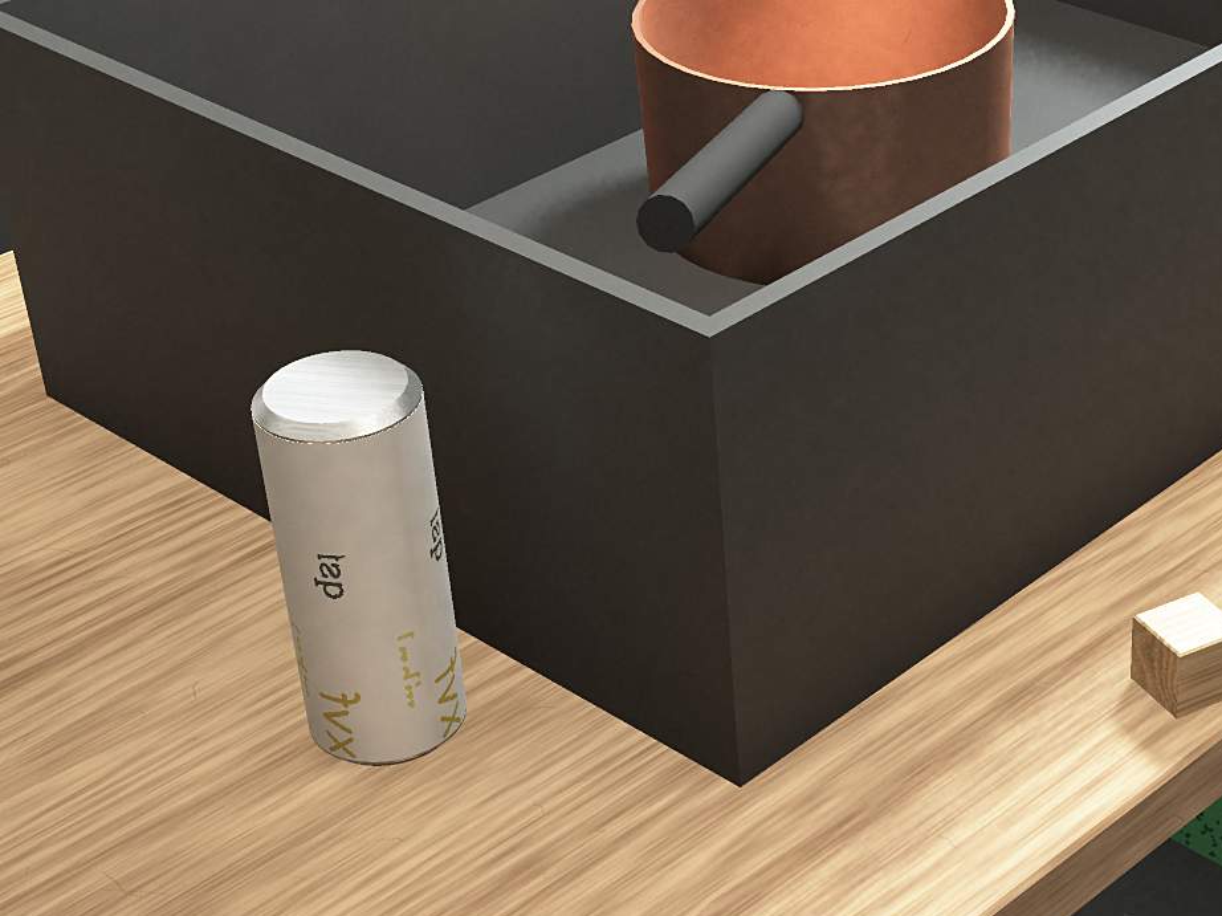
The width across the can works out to 5.1 centimeters.
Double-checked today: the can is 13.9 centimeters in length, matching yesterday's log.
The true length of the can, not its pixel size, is 13.9 centimeters.
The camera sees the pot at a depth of 109.7 centimeters.
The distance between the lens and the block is 87.2 centimeters.
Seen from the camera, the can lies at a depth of 82 centimeters.
